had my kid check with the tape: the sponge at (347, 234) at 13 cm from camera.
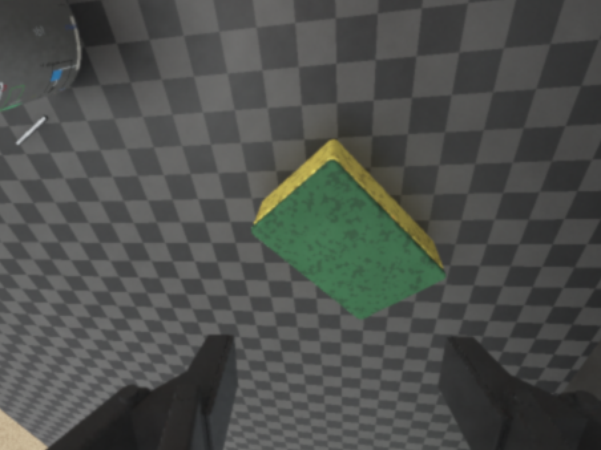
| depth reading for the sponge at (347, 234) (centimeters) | 13 |
